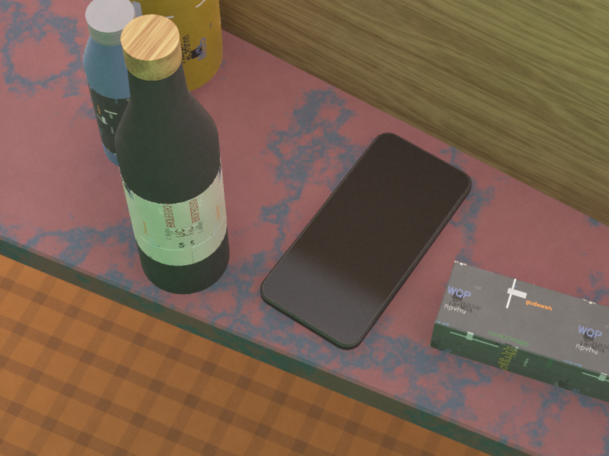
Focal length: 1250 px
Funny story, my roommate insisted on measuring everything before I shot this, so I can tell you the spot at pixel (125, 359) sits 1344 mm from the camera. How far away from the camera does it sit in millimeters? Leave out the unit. 1344
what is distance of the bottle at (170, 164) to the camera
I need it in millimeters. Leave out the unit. 611
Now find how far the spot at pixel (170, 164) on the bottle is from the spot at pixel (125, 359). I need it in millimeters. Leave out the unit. 764
